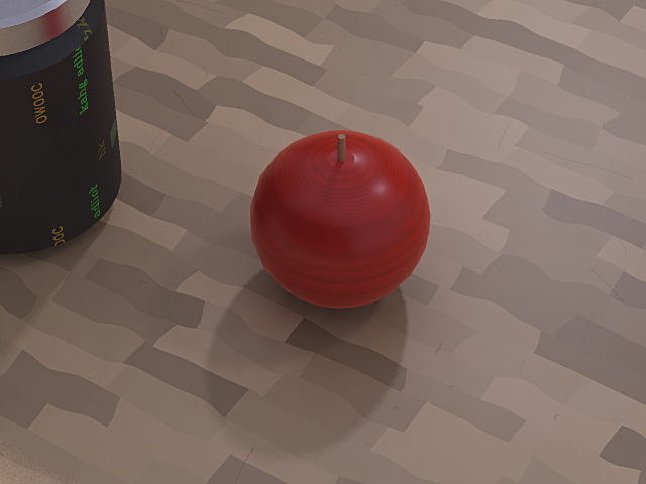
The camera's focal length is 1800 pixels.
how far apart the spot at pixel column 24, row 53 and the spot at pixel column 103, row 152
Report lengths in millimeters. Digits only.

62

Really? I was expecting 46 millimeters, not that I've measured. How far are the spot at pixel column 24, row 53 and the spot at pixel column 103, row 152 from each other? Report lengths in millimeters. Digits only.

62

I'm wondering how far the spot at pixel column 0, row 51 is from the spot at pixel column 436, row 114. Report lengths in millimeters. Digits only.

189

